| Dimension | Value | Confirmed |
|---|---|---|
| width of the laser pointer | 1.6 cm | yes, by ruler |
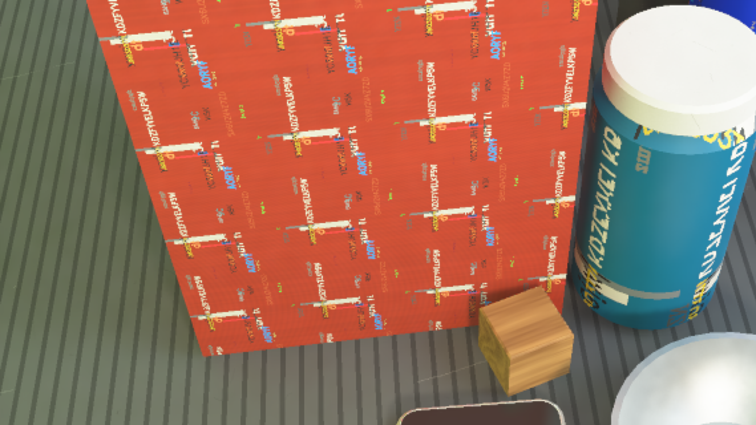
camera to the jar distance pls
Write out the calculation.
True span ≈ 6.6 cm
Edge pixels: (587, 144), (744, 189)
Span in the image = √((744 − 587)² + (189 − 144)²) = 163 px
Focal length ≈ 1110 px
Distance from the camera = focal length × true span / span in the image = 1110 × 6.6 / 163 = 44.9 cm
